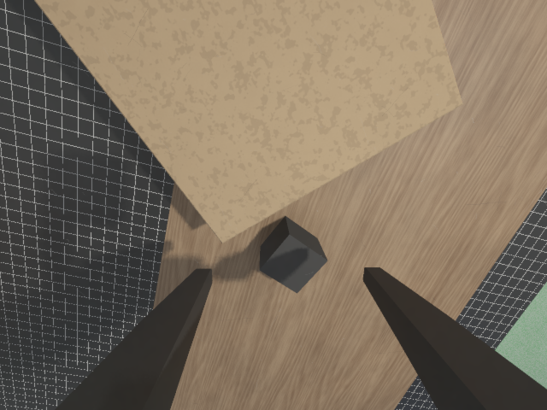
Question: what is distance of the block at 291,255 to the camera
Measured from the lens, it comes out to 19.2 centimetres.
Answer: 19.2 centimetres

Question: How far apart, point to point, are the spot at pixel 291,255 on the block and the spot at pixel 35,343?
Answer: ~32.2 centimetres

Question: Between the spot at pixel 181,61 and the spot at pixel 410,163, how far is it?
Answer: ~19.9 centimetres

